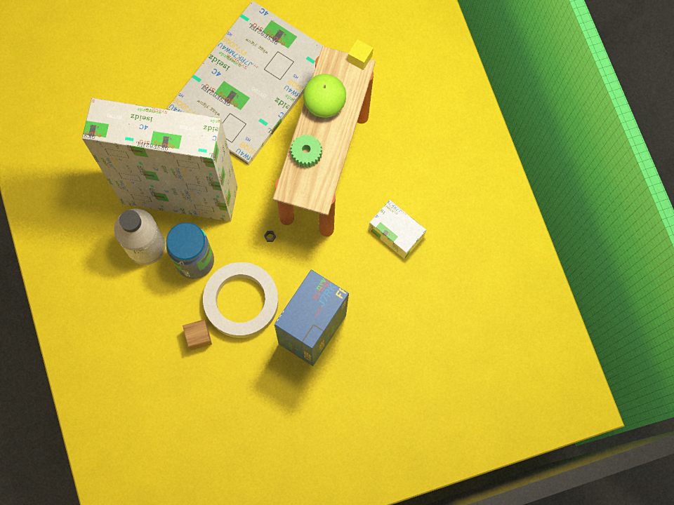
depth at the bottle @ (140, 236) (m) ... 1.48
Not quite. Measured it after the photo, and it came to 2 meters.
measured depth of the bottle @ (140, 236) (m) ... 2
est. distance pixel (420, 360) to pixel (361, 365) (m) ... 0.12
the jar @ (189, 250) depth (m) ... 1.99
